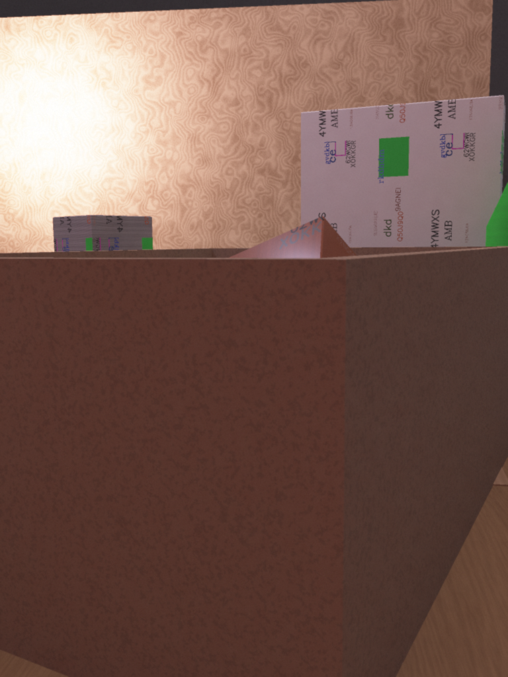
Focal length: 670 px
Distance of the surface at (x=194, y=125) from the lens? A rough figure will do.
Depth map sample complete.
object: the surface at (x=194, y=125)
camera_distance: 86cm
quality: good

86cm.

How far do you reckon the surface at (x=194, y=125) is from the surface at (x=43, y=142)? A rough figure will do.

20cm.

